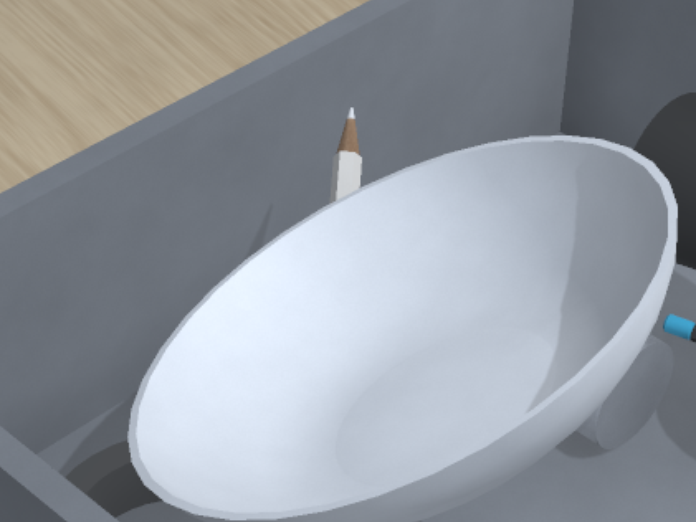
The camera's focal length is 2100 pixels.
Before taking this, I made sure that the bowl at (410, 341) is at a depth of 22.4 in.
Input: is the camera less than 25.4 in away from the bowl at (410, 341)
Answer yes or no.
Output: yes
